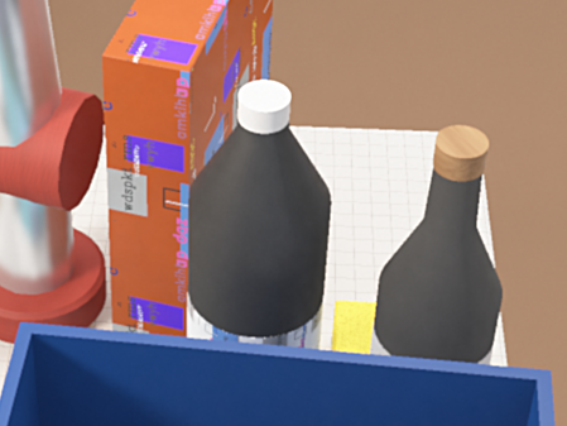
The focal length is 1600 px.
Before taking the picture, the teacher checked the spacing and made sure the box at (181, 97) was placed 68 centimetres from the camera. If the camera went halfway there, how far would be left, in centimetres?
34 cm
